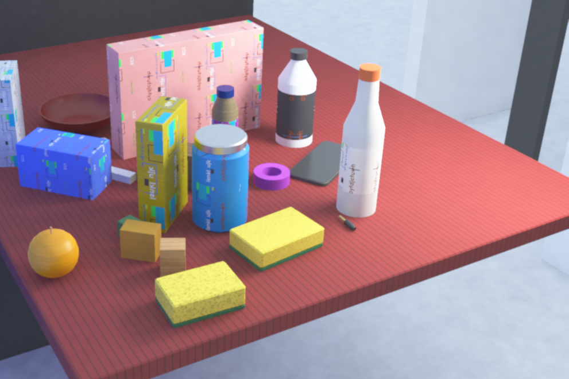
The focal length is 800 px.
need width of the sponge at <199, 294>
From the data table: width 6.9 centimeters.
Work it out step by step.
Actual span = 6.9 cm (given)
Answer: 6.9 cm
